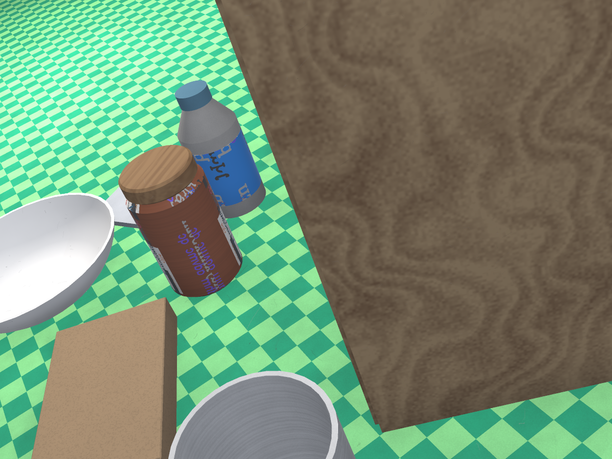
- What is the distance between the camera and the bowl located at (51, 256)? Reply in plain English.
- Relative to the camera, the bowl located at (51, 256) sits at a depth of 71 cm.
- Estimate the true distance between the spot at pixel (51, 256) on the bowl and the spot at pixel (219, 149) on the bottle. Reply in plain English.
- A straight line from the spot at pixel (51, 256) on the bowl to the spot at pixel (219, 149) on the bottle would be 21.5 cm long.
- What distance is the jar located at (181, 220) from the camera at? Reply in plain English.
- The camera is separated from the jar located at (181, 220) by 54.8 cm.
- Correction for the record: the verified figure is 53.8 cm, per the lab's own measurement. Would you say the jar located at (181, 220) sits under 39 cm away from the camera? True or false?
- false
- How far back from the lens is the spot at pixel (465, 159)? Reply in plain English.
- The spot at pixel (465, 159) has a depth from the camera of 32.3 cm.
